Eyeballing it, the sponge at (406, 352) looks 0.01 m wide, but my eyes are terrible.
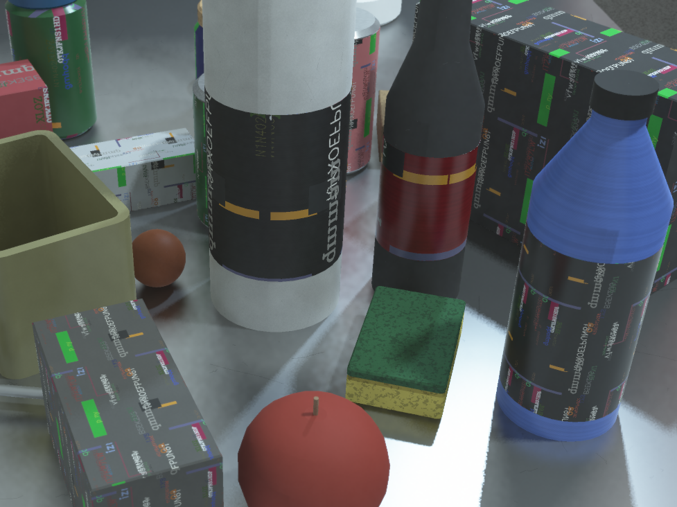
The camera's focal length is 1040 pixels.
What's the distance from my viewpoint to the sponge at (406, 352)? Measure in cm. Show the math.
Actual size ≈ 5.8 cm
Edges: (356, 340), (454, 360)
Size in the image = sqrt((454 - 356)^2 + (360 - 340)^2) = 100 px
Distance = focal length * actual size / size in the image = 1040 * 5.8 / 100 = 60.3 cm
